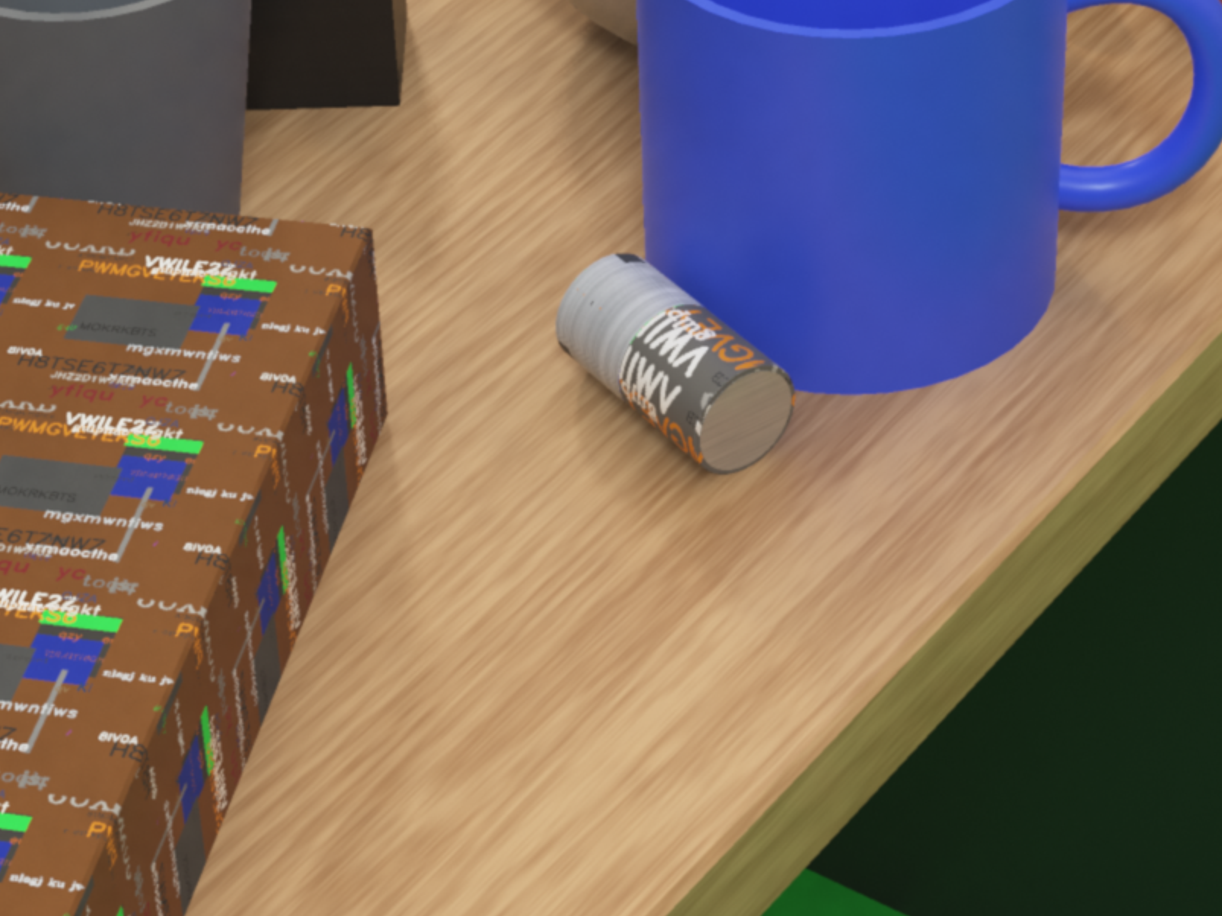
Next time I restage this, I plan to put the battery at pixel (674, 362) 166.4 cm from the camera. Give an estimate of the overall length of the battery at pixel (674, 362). I'd put the battery at pixel (674, 362) at 5.6 cm.
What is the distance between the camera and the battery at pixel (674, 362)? Maybe 81.7 cm.
